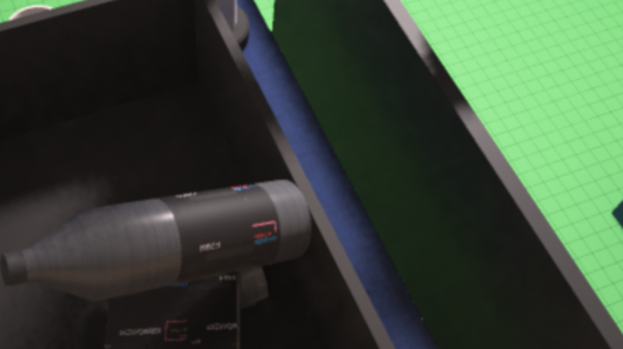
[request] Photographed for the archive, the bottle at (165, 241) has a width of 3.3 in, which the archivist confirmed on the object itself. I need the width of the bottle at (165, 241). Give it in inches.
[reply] 3.3 in.
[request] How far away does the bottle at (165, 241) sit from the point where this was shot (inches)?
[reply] Around 28.4 in.
